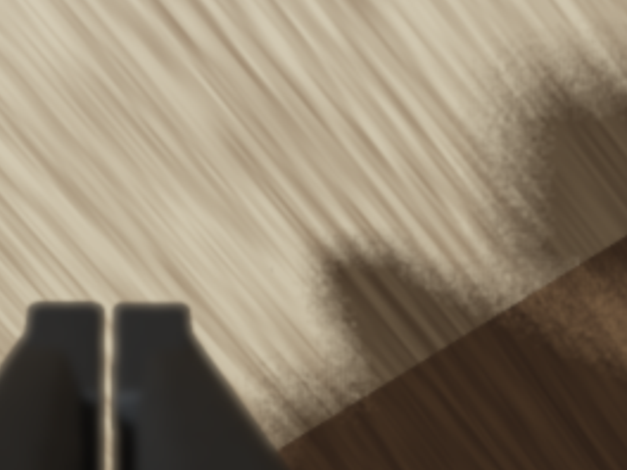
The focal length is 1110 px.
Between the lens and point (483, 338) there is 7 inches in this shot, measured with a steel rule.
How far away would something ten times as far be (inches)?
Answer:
70 inches
